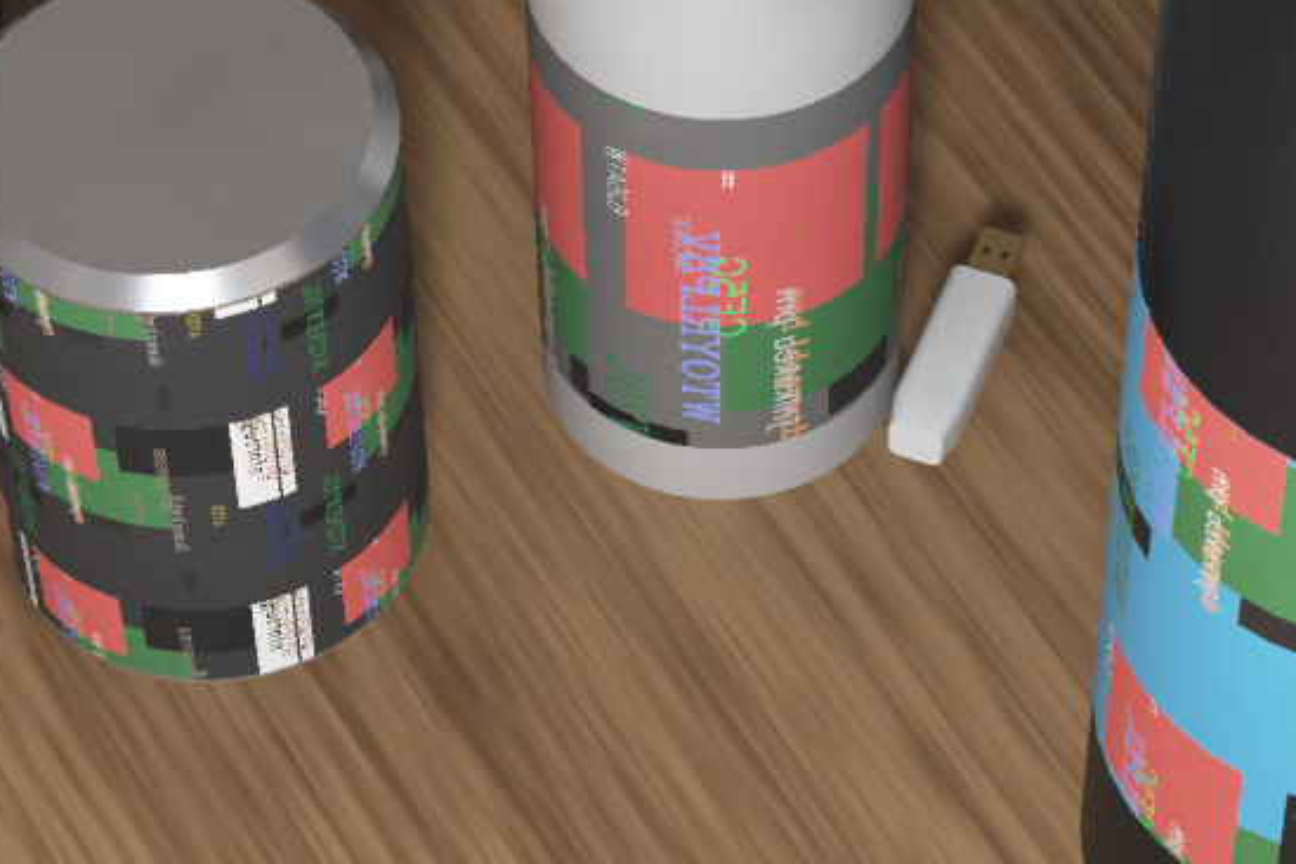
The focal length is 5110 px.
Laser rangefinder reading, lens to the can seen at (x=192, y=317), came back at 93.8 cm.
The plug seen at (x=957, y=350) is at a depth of 107.5 cm.
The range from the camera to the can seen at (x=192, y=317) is 93.8 cm.
